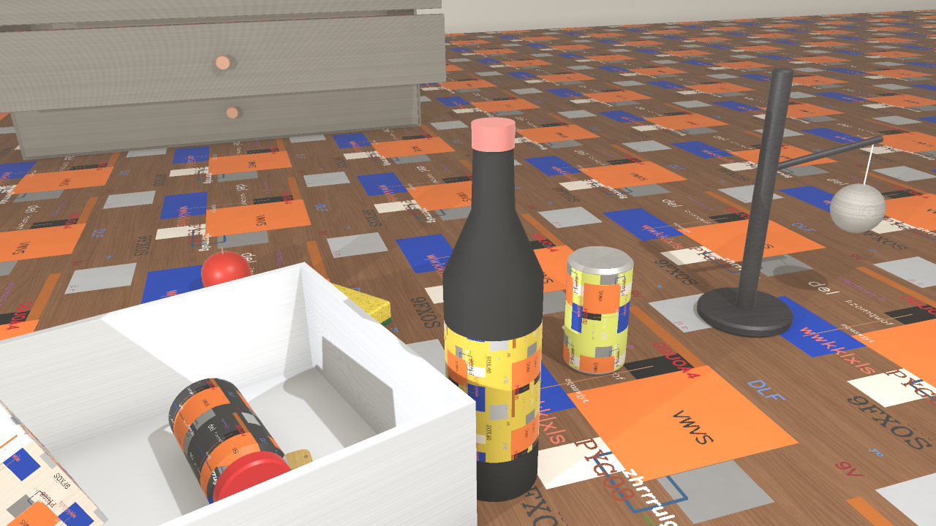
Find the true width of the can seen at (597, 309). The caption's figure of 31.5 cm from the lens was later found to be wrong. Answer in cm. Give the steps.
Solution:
Depth: about 72.1 cm
Edges: (565, 309), (629, 312)
Size in pixels = sqrt((629 - 565)^2 + (312 - 309)^2) = 64 px
Focal length: about 710 px
Real size = depth * size in pixels / focal length = 72.1 * 64 / 710 = 6.5 cm
